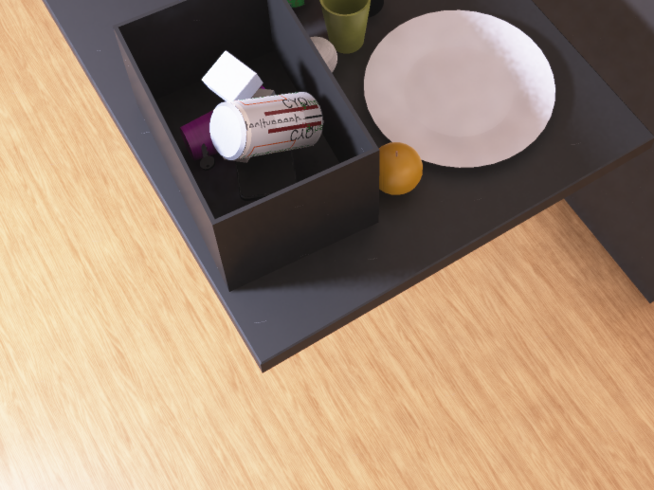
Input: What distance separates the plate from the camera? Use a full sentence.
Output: In camera coordinates, the plate has a depth of 1.48 m.
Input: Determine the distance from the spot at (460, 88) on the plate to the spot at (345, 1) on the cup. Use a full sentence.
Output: Measured point to point, the spot at (460, 88) on the plate and the spot at (345, 1) on the cup are 0.19 m apart.
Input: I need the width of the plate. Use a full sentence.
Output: For the plate, the width is 0.25 m.
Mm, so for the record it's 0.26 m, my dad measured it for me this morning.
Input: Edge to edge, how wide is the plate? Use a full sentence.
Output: For the plate, the width is 0.26 m.
